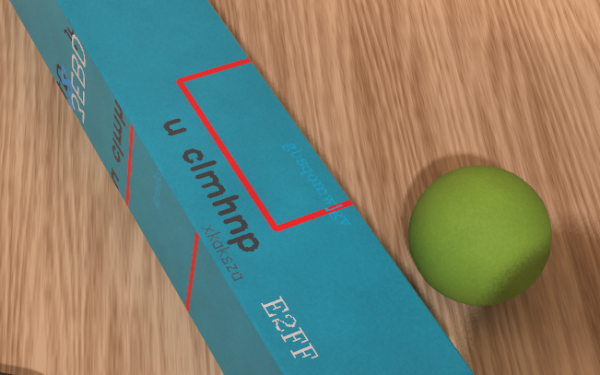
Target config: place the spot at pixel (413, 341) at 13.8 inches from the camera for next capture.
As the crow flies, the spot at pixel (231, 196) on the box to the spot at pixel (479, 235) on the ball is 2.7 inches.
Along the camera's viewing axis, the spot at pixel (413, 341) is 11.8 inches out.
